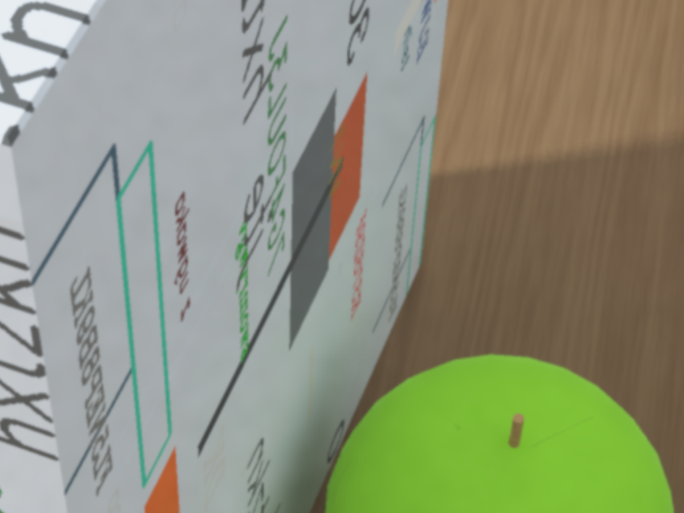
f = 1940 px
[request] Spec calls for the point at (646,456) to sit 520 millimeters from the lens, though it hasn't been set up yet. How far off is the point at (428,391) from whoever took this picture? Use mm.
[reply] 450
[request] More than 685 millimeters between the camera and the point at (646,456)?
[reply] no
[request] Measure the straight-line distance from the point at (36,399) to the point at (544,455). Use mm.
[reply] 182
